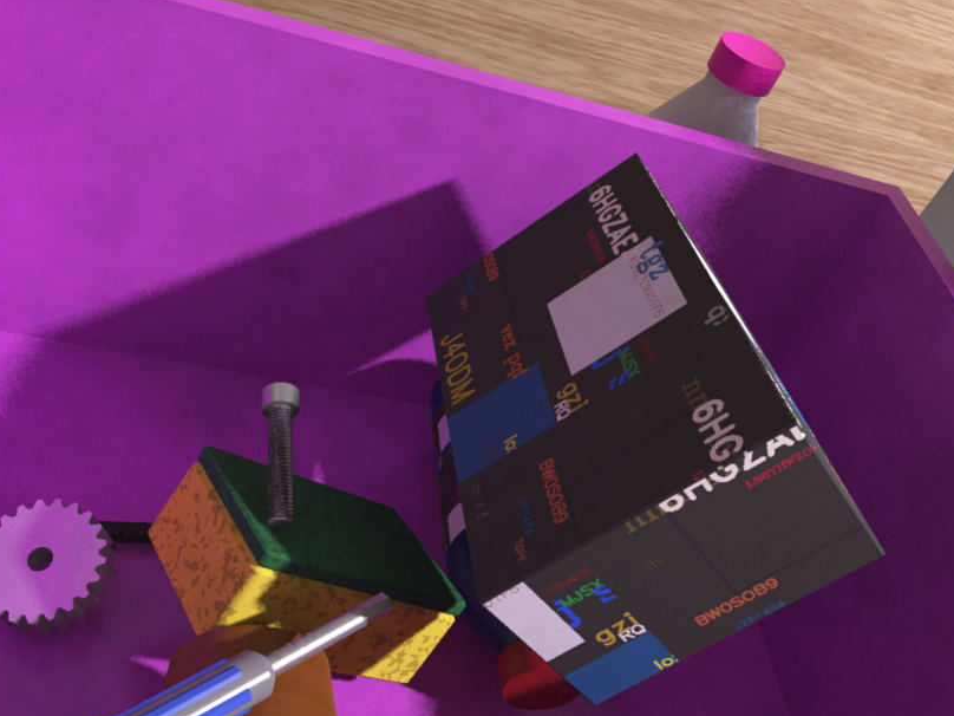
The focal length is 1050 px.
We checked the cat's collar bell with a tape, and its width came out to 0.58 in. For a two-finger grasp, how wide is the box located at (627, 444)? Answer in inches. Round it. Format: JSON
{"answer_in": 4}
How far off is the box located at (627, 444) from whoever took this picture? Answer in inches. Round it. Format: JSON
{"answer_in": 11}
